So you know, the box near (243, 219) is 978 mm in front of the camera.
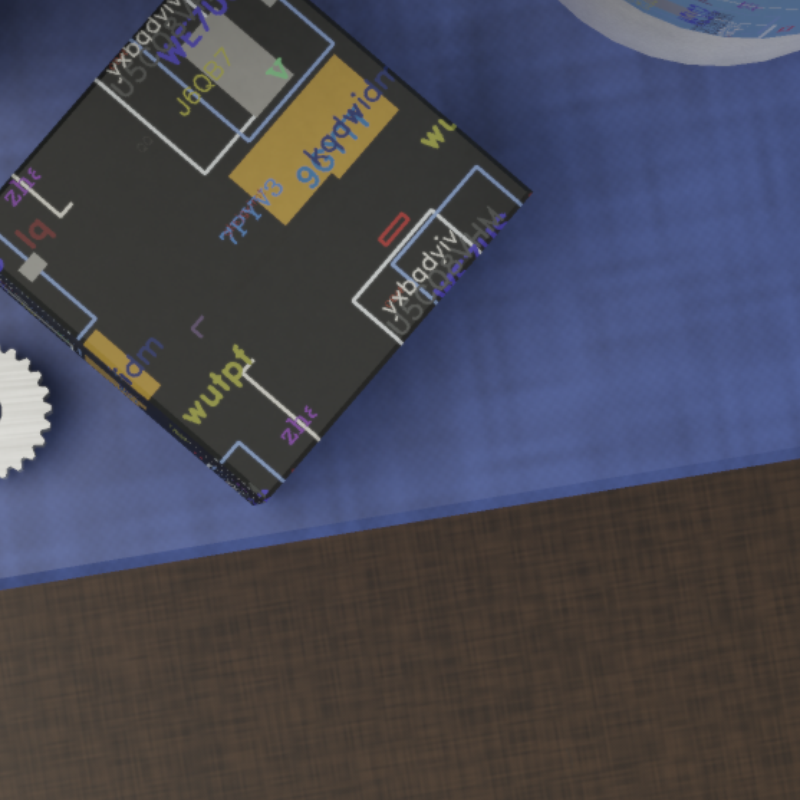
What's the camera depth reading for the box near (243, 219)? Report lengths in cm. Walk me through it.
Depth = 97.8 cm, as given
No estimate is needed, so the answer is 97.8 cm.
